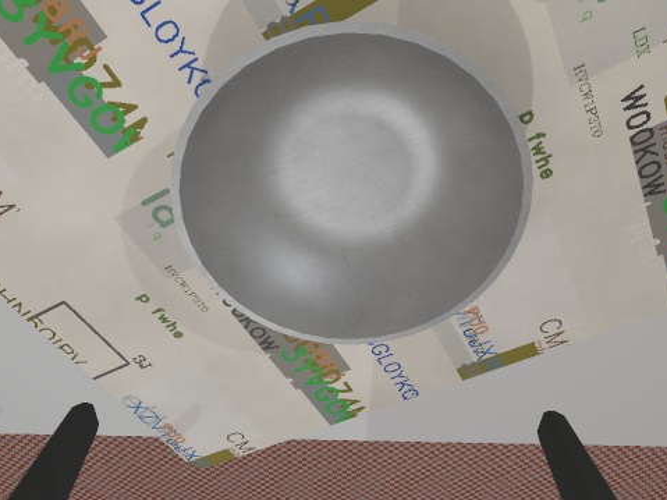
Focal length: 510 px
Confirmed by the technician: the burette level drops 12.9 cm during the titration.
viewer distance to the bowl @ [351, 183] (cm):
19.9
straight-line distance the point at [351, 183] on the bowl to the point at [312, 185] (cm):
1.5
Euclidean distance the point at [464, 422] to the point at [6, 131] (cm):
25.8
